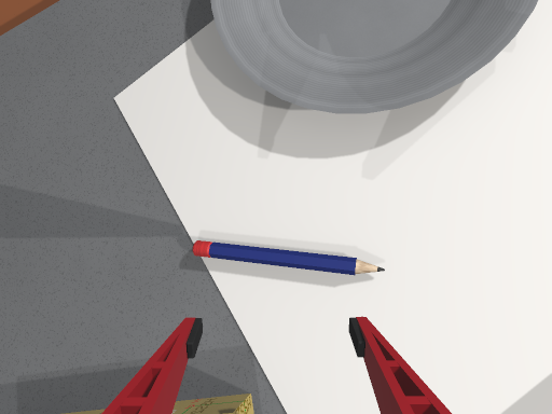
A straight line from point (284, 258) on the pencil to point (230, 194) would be 5.4 centimetres long.
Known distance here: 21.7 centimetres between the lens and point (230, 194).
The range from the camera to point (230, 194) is 21.7 centimetres.
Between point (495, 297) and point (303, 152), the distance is 12 centimetres.
